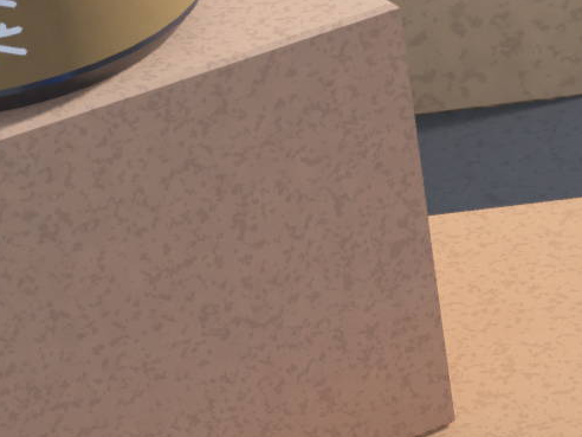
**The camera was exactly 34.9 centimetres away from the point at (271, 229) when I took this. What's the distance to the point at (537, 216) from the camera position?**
44.6 centimetres

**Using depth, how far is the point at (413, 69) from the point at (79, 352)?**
28.3 centimetres

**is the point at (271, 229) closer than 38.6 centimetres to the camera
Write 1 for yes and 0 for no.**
1

